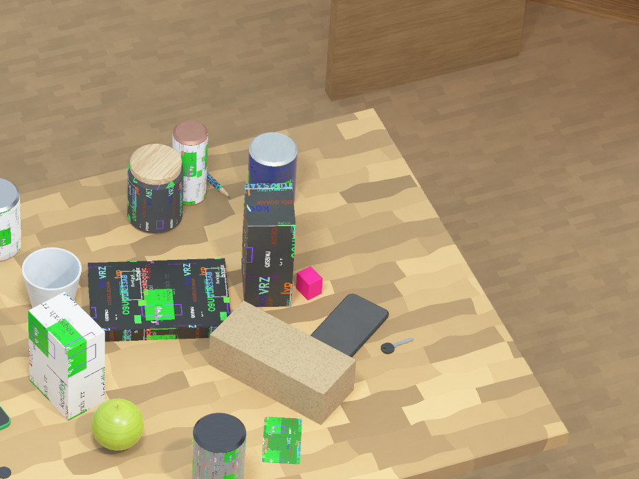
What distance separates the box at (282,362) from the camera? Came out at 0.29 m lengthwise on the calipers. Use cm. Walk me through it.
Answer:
True size ≈ 29.0 cm (your figure)
Opposite edges: (217, 327), (347, 397)
Apparent size = √((347 - 217)² + (397 - 327)²) = 148 px
Focal length ≈ 3200 px
Depth = focal length × true size / apparent size = 3200 × 29.0 / 148 = 627.0 cm
